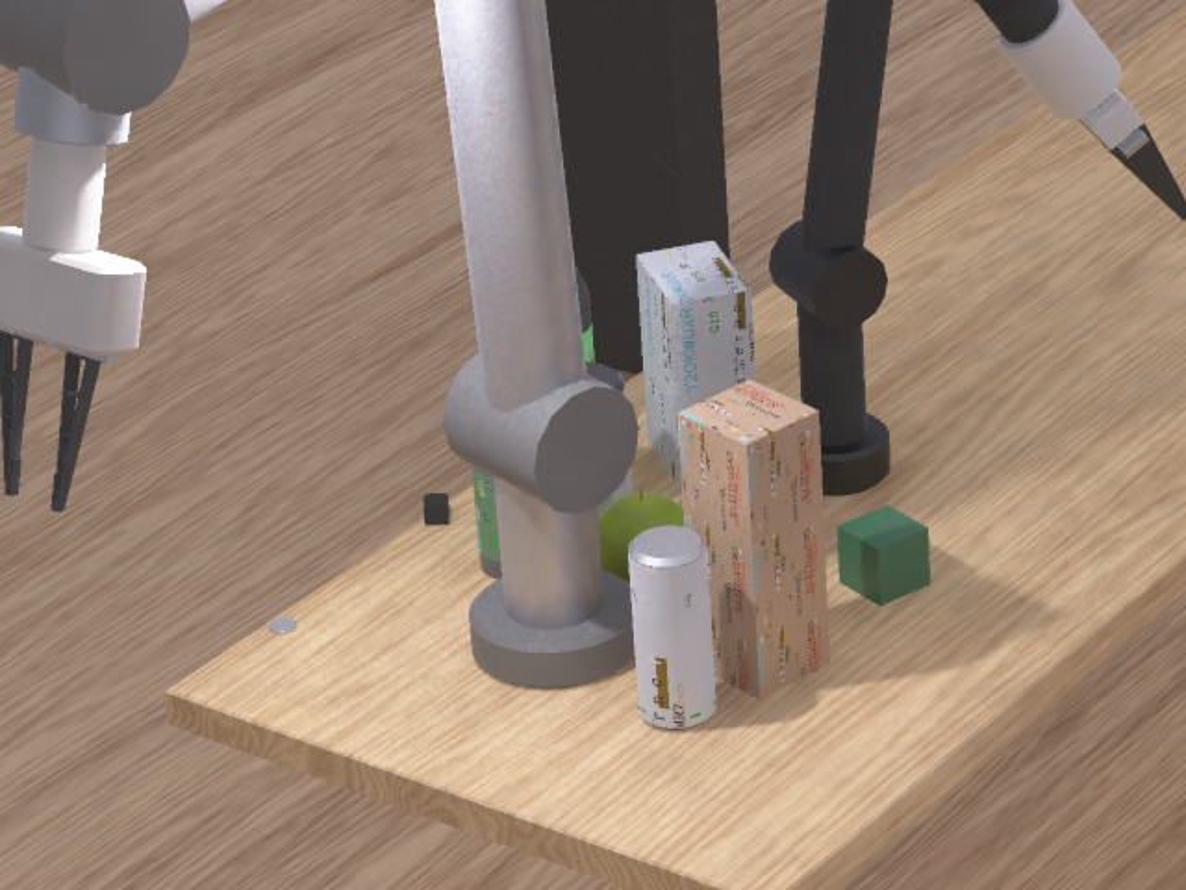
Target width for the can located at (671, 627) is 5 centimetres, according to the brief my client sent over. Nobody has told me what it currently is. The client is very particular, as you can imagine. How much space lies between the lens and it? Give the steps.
Actual size ~ 5.1 cm
Edges: (634, 630), (710, 625)
Apparent size = sqrt((710 - 634)**2 + (630 - 625)**2) = 76 px
Focal length ~ 4520 px
Depth = focal length * actual size / apparent size = 4520 * 5.1 / 76 = 303.3 cm
